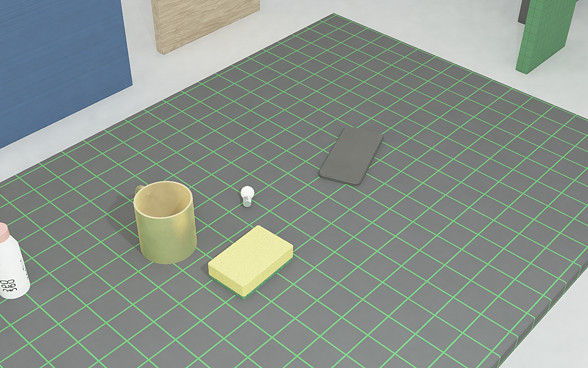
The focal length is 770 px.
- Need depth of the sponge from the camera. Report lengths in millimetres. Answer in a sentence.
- The camera depth at the sponge is 1139 millimetres.
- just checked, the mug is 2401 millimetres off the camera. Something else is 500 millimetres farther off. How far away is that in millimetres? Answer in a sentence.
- It works out to 2901 millimetres.
